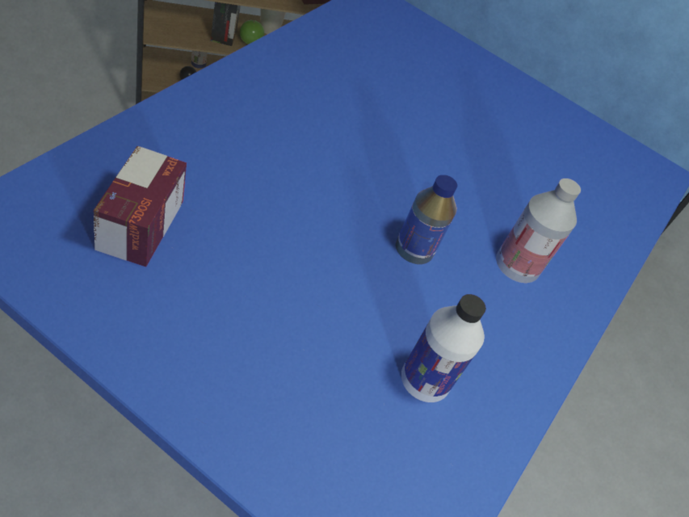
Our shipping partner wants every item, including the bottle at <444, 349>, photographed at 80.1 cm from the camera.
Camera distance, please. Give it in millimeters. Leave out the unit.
802

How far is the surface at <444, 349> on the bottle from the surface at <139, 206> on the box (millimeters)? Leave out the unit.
402

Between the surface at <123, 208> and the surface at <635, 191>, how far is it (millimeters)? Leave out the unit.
869

